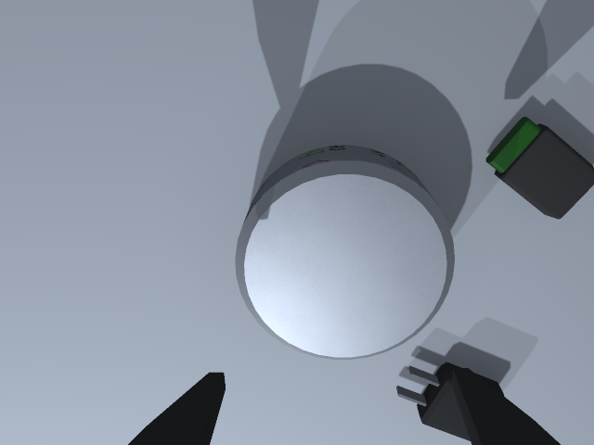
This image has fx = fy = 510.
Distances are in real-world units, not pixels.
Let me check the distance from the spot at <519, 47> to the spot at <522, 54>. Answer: 0.1 inches
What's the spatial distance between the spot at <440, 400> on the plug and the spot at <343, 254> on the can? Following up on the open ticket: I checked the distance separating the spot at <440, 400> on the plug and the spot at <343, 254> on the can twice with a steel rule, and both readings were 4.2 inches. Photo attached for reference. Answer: 4.2 inches
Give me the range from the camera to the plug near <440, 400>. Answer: 10 inches
